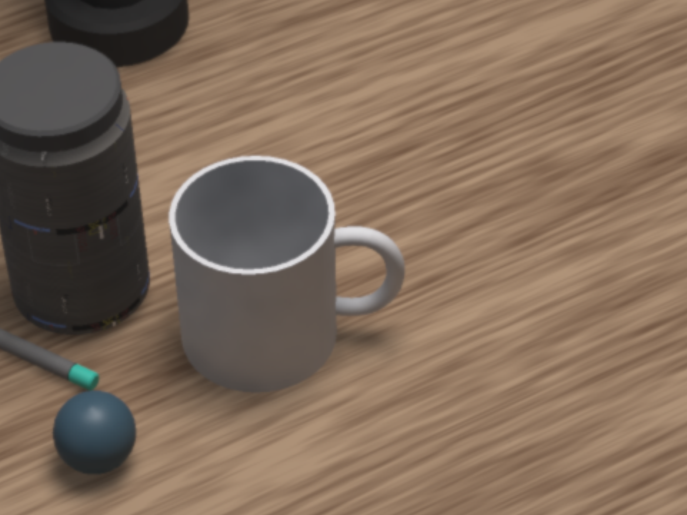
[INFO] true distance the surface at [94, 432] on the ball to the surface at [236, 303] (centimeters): 9.6
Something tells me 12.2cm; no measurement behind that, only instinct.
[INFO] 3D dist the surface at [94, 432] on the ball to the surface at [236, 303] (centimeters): 9.6
